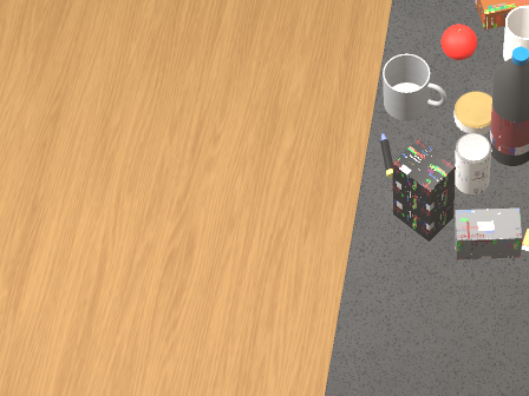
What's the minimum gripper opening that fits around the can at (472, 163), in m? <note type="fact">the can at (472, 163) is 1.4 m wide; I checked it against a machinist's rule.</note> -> That 1.4 m doesn't fit this picture. I'd estimate 0.06 m.
